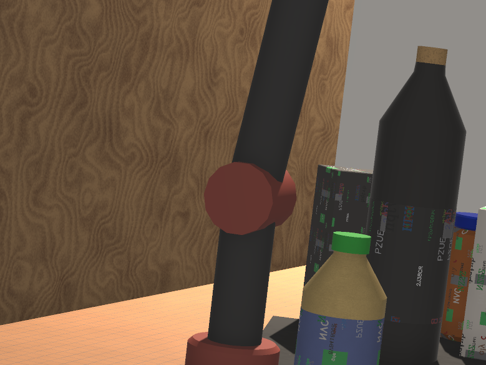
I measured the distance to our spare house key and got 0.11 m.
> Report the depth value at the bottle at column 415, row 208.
approximately 1.41 m
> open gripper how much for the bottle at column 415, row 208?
approximately 0.09 m
